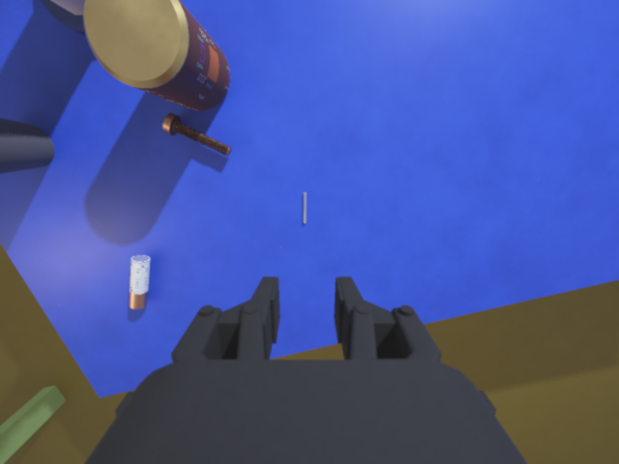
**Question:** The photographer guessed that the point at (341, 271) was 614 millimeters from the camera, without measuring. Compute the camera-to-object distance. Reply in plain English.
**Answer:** Close to 353 millimeters.

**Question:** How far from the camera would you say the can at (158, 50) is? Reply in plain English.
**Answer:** Somewhere near 185 millimeters.

